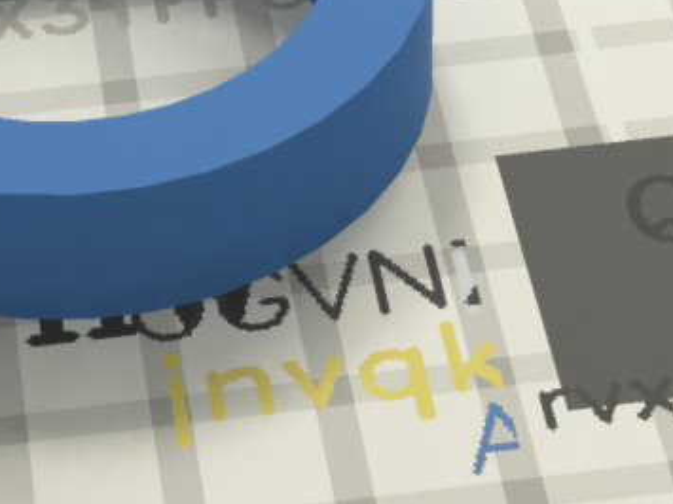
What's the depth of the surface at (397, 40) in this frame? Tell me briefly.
The depth is 43.5 centimetres.
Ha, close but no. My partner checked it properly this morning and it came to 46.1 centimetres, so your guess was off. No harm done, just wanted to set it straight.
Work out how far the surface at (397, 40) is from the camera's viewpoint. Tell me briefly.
Depth: 46.1 centimetres.
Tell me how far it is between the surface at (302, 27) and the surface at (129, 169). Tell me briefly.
It comes to 4 centimetres.
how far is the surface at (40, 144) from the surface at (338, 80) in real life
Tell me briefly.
Straight line: 4.5 centimetres.
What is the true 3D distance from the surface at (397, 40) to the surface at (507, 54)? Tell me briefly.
I get 4.1 centimetres.
